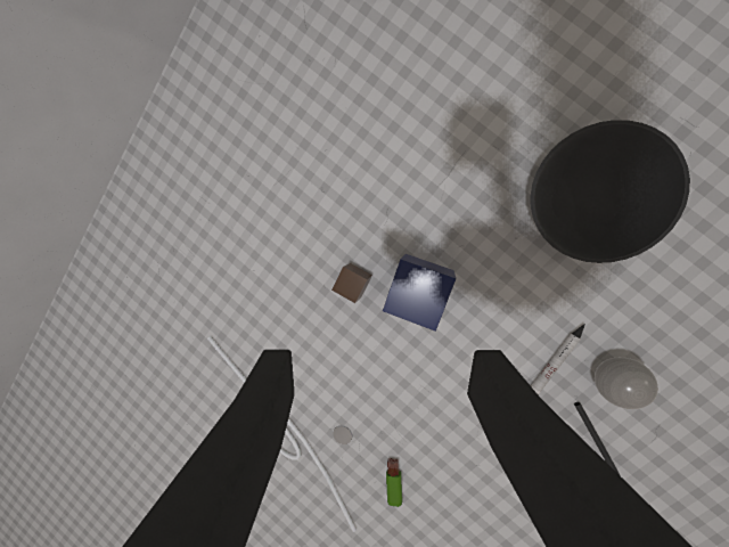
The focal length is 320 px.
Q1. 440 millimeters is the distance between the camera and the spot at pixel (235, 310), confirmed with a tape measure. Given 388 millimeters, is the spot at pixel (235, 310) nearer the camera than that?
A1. no

